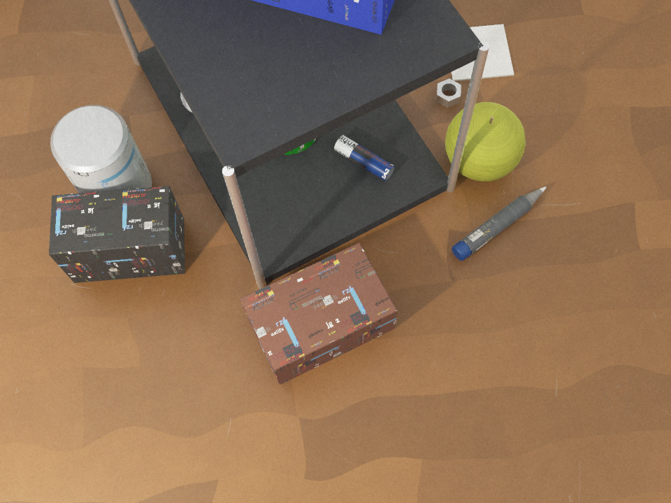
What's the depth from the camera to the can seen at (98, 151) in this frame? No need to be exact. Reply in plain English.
Estimated at 78cm.
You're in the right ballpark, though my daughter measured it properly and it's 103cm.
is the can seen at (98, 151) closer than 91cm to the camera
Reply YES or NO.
NO
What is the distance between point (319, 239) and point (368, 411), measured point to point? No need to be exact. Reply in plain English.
I get 23cm.
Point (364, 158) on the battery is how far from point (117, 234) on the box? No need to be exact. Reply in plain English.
Straight line: 34cm.
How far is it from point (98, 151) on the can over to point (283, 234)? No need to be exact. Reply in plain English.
I get 26cm.
